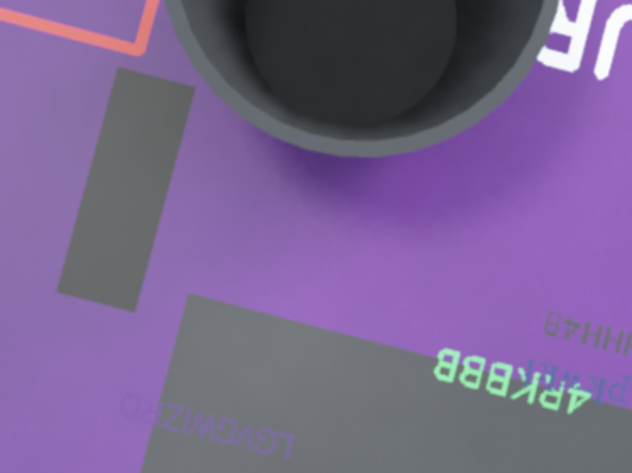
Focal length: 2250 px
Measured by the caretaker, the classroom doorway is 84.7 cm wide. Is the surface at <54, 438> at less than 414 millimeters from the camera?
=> No
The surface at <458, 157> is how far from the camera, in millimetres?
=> I'd say 507 millimeters.
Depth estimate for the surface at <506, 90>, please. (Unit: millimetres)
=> Around 420 millimeters.
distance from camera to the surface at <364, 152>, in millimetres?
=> The surface at <364, 152> sits about 419 millimeters away.
